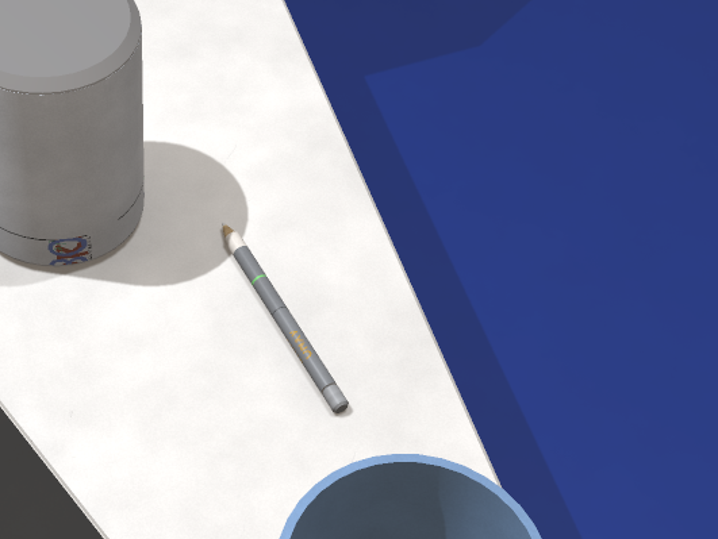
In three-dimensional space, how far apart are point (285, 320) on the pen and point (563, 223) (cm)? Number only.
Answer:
94.9
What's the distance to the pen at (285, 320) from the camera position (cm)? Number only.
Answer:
61.9
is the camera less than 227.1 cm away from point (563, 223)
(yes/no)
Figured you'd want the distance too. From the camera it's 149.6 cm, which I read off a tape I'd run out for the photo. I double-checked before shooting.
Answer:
Yes
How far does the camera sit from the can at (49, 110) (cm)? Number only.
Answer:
54.3
